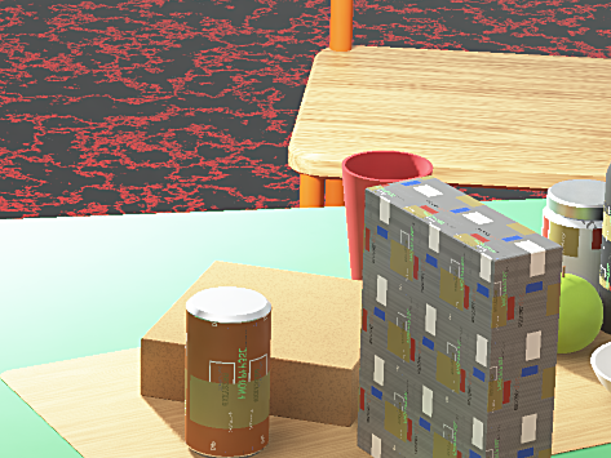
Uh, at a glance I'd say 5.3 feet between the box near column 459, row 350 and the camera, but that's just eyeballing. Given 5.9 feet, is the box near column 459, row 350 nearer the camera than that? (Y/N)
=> N.
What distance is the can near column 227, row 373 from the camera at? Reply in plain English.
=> The depth is 8.4 feet.
